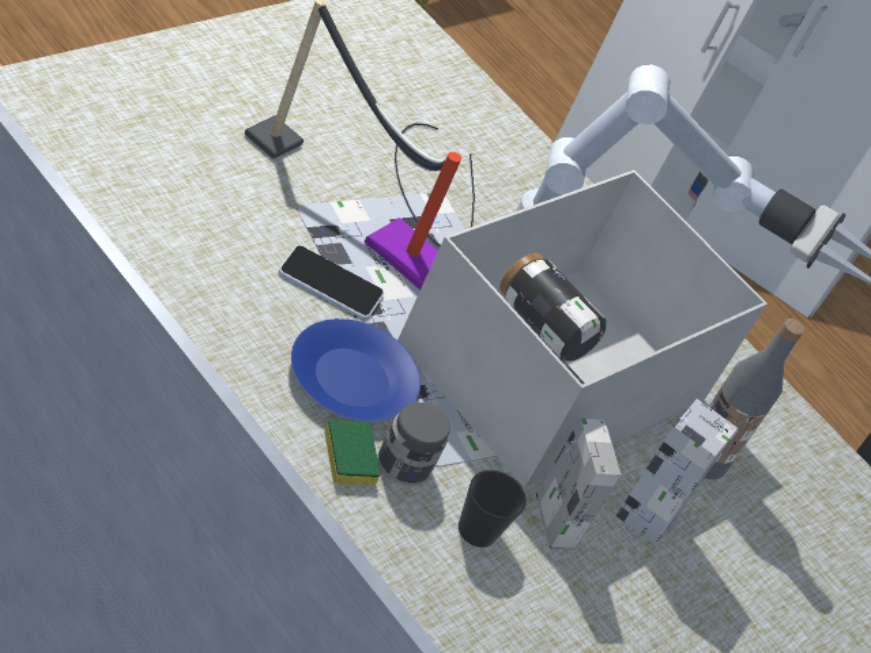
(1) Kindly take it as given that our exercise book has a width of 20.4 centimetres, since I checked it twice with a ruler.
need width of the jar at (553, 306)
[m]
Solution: 0.08 metres.
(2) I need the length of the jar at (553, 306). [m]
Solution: 0.16 metres.
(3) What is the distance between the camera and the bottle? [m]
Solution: 2.53 metres.
